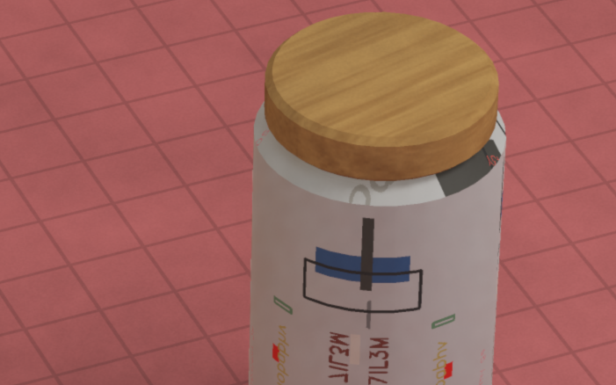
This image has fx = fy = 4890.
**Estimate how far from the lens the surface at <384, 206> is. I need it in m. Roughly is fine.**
1.3 m

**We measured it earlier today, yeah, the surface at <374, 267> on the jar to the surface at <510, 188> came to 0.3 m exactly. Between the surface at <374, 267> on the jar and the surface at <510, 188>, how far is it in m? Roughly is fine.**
0.3 m

